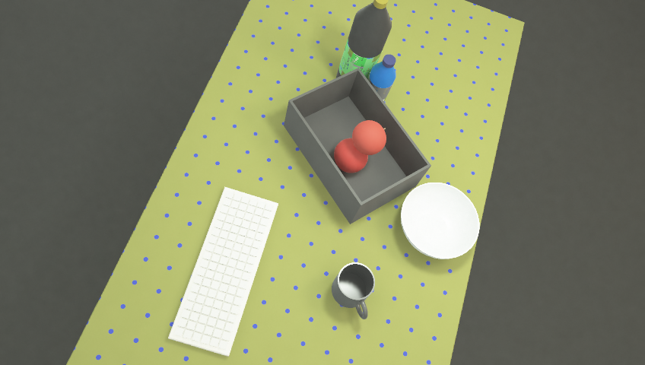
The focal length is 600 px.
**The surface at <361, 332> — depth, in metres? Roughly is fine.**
1.3 m

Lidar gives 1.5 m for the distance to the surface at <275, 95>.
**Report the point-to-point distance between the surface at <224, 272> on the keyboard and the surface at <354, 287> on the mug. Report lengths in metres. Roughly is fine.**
0.3 m

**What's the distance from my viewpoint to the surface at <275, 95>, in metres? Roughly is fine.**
1.5 m

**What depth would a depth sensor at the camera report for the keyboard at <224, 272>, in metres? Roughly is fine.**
1.3 m

